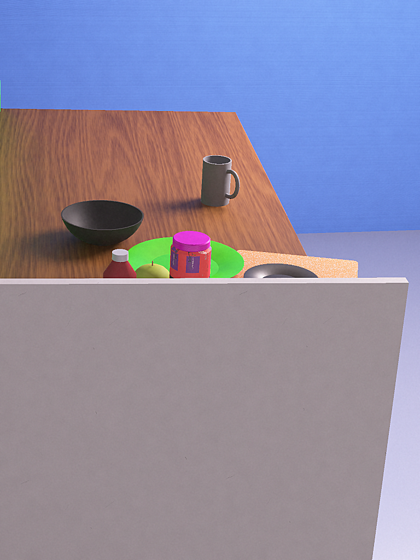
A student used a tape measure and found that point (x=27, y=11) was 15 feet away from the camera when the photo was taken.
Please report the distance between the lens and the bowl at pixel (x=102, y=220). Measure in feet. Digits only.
8.9
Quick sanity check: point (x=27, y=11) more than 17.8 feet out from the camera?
No.
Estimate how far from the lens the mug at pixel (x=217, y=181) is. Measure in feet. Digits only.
9.4
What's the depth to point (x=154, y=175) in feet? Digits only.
10.1
